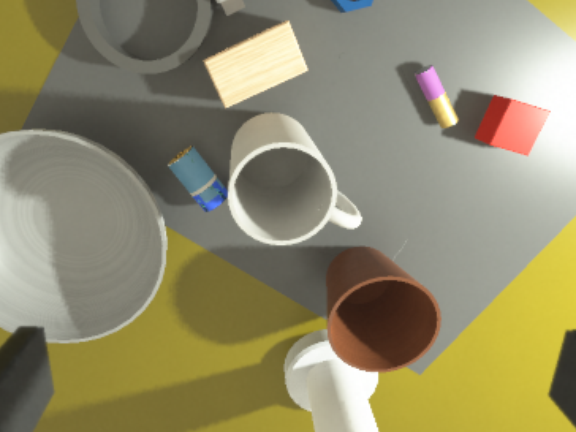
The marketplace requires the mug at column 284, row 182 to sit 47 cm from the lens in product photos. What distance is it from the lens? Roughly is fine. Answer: It's 39 cm away.
